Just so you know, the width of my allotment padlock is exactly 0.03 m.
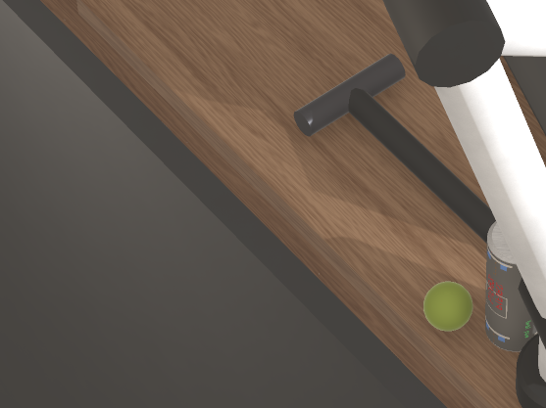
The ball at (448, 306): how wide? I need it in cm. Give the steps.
Depth ≈ 247.9 cm
Endpoints: (423, 306), (471, 306)
Span in the image = 471 − 423 = 48 px
Focal length ≈ 2890 px
Physical span = depth × span in the image ÷ focal length = 247.9 × 48 ÷ 2890 = 4.1 cm
